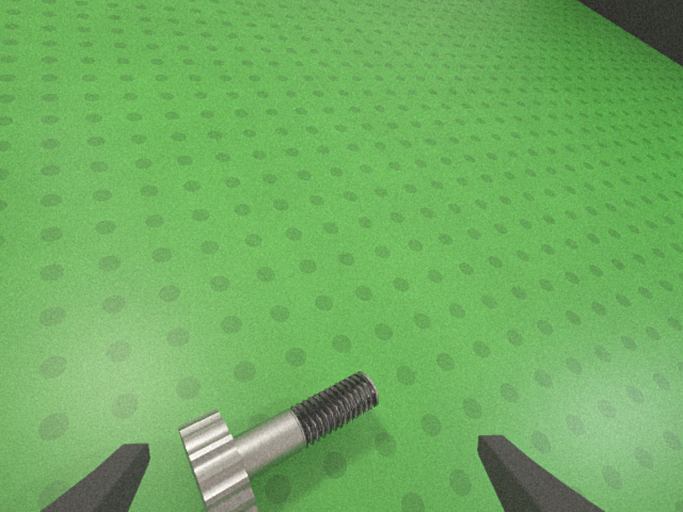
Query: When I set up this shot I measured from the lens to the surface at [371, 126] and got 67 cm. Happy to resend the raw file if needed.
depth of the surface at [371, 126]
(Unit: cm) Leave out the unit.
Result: 67
